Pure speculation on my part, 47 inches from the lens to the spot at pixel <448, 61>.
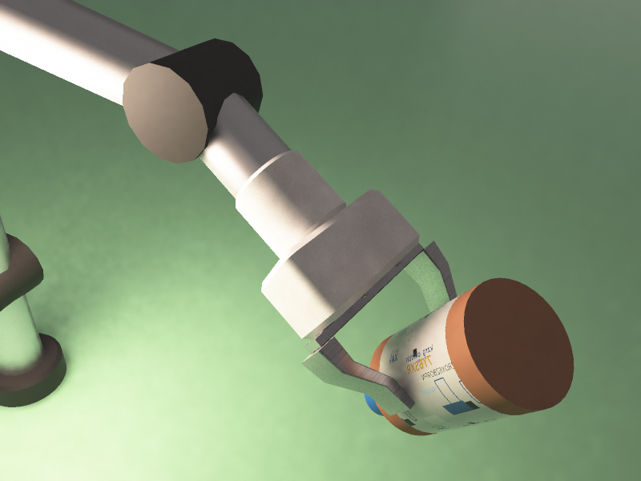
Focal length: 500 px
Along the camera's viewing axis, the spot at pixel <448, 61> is 69.3 inches out.
